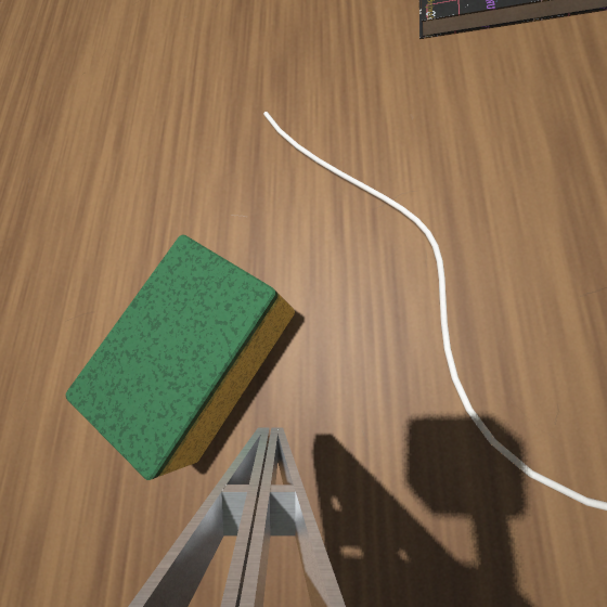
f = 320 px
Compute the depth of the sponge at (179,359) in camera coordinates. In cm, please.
14.4cm
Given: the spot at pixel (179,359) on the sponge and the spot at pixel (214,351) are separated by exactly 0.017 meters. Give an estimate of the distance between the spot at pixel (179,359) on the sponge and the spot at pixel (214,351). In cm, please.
1.7cm
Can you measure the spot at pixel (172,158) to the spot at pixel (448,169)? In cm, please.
18.5cm
